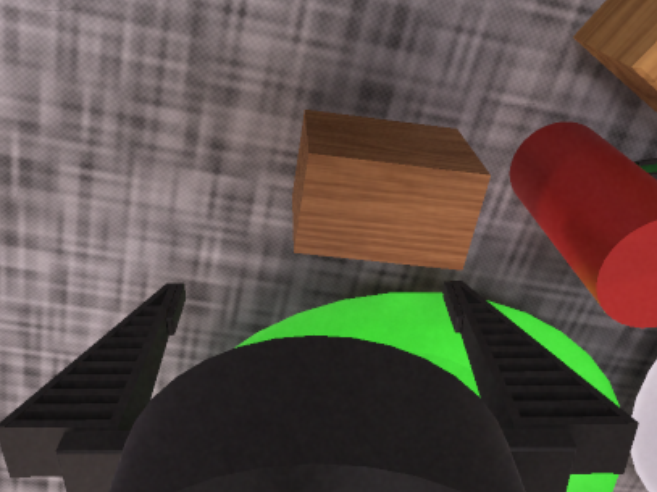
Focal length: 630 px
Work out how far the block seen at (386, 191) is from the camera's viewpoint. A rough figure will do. 20 cm.
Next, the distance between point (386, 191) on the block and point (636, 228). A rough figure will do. 7 cm.
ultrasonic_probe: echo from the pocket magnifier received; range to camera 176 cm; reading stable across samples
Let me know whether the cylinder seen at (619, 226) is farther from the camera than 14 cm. Yes.
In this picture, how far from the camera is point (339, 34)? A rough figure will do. 22 cm.
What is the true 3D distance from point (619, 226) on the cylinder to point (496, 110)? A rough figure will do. 7 cm.
